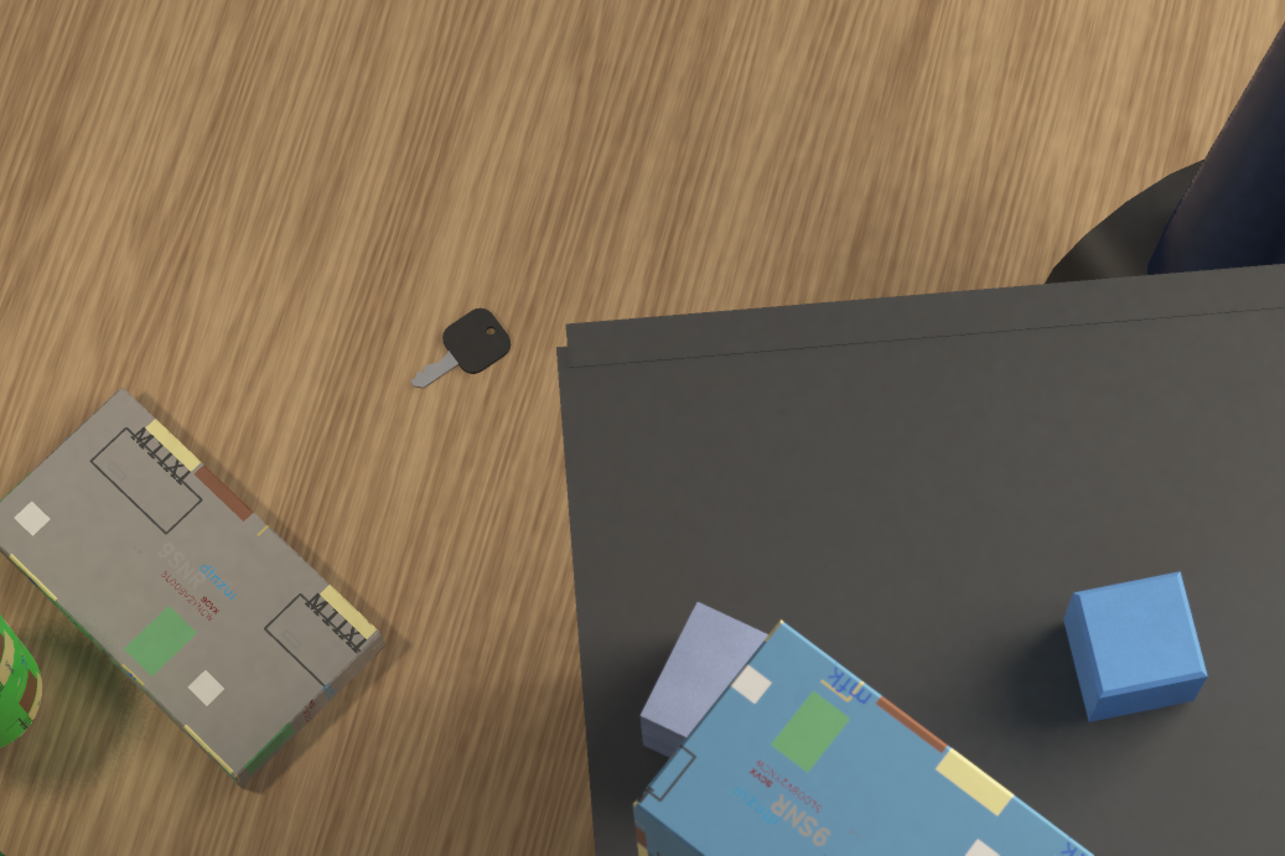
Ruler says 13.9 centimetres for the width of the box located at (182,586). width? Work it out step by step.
Actual span = 13.9 cm (given)
No estimate is needed, so the answer is 13.9 cm.
